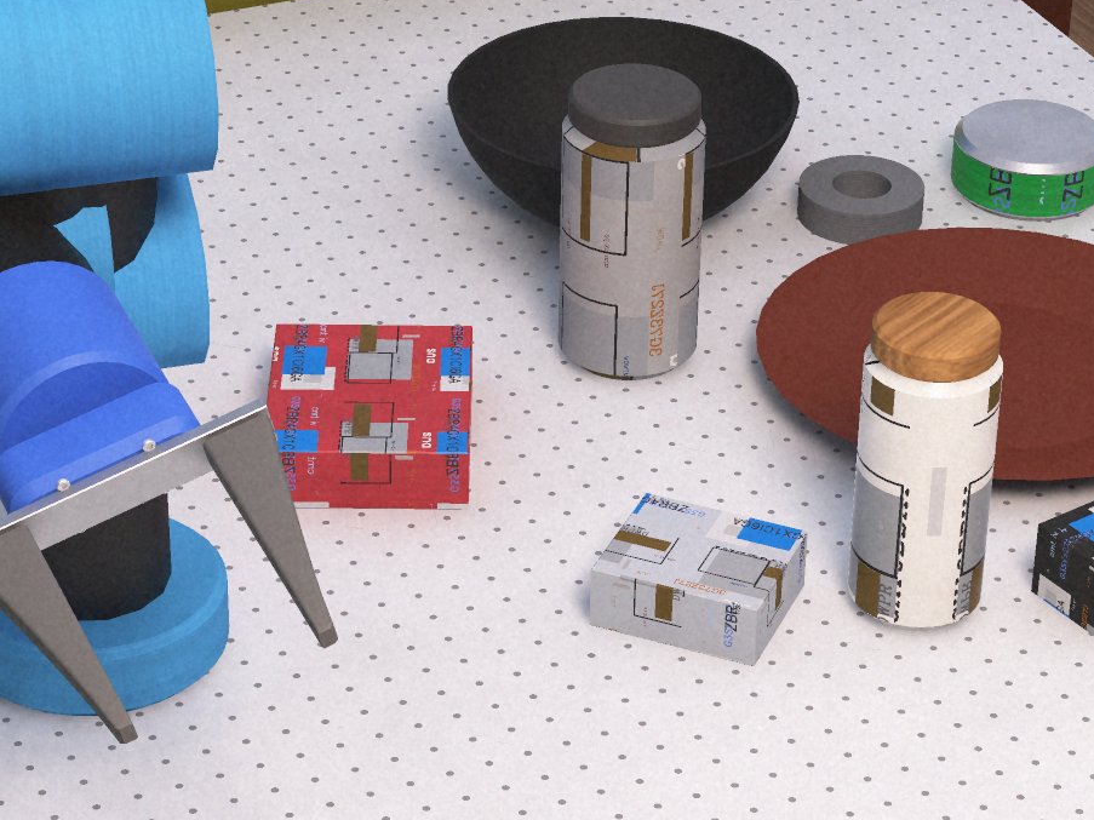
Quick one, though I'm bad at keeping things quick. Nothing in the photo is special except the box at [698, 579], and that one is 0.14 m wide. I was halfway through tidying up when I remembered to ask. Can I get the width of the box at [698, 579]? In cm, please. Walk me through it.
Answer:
Physical size = 14.0 cm, as given
No estimate is needed, so the answer is 14.0 cm.
